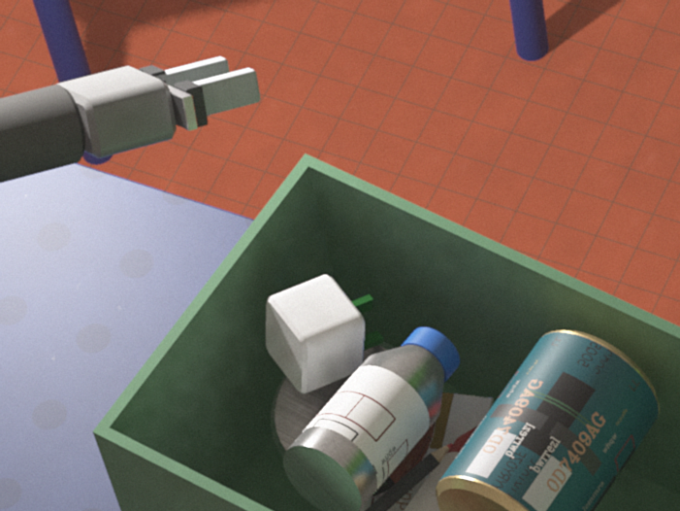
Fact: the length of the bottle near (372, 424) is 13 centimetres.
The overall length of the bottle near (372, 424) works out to 13 centimetres.
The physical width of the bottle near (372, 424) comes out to 5 centimetres.
